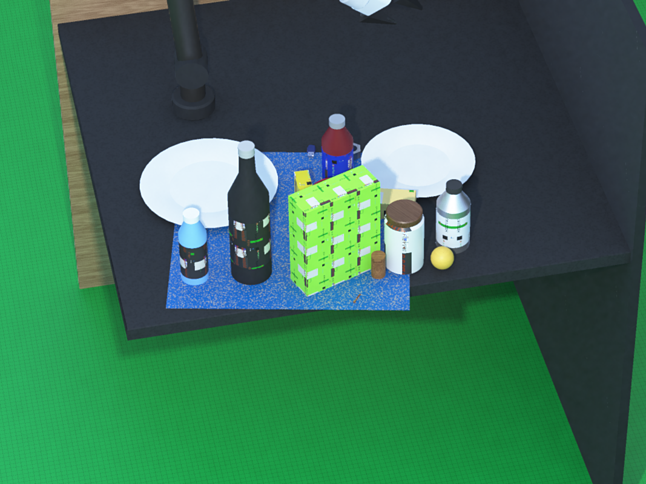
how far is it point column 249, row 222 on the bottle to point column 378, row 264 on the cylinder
0.9 ft
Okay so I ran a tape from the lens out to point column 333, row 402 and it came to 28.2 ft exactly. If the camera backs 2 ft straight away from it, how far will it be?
30.2 ft
